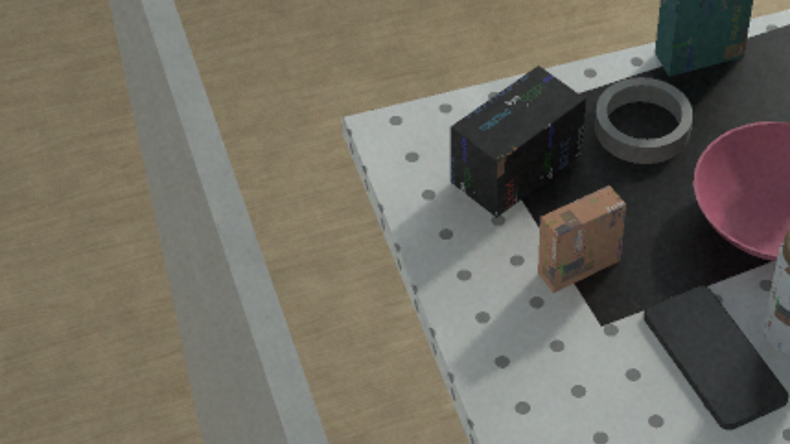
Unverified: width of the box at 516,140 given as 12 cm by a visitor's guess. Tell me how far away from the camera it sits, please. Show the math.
Actual span ≈ 10.0 cm
Endpoints: (488, 100), (547, 180)
Apparent span = sqrt((547 - 488)^2 + (180 - 100)^2) = 99 px
Focal length ≈ 1720 px
Distance from the camera = focal length * actual span / apparent span = 1720 * 10.0 / 99 = 173.7 cm
